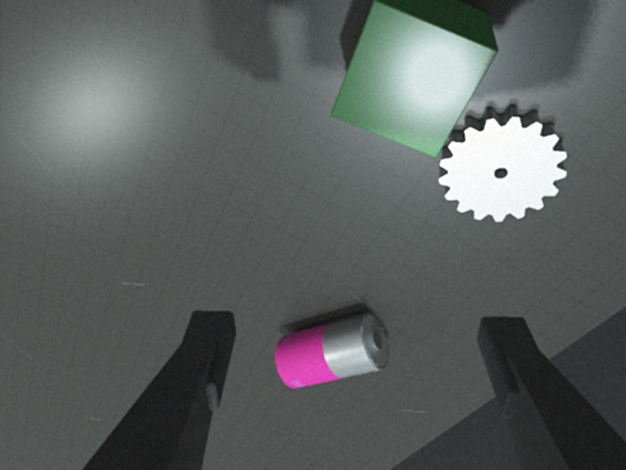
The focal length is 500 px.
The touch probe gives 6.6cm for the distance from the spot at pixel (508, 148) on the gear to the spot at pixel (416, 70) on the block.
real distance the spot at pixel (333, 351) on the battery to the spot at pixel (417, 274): 6.5cm
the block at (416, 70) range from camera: 16.1cm
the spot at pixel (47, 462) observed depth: 54.6cm
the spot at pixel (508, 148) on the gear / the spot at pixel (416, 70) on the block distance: 6.6cm
